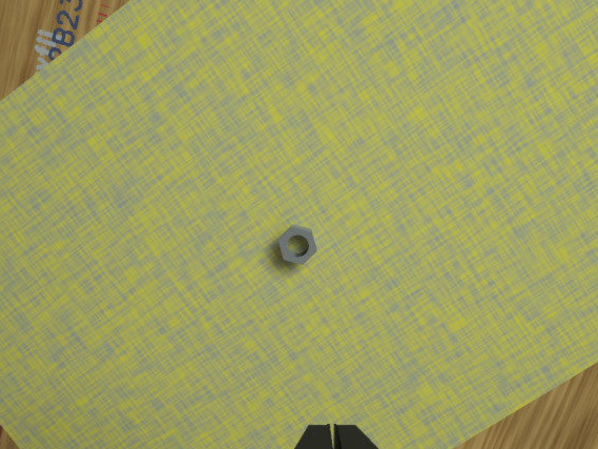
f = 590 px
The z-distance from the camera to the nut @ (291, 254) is 33 centimetres.
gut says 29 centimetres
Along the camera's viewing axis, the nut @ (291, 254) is 33 centimetres out.
